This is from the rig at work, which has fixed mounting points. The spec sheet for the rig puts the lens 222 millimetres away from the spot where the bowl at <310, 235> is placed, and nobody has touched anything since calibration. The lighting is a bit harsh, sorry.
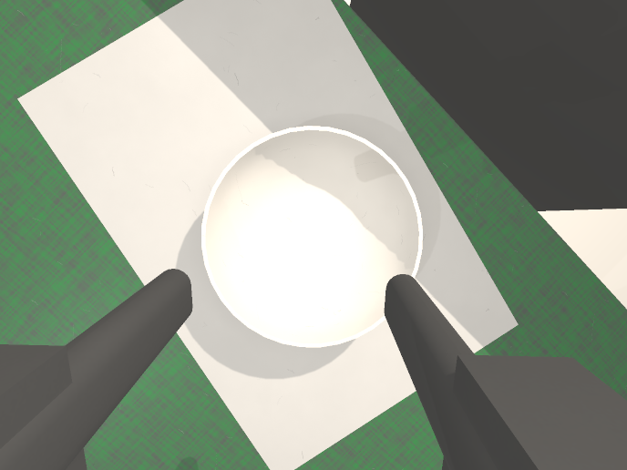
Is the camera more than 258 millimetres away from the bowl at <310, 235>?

no

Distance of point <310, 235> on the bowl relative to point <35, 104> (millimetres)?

189 millimetres

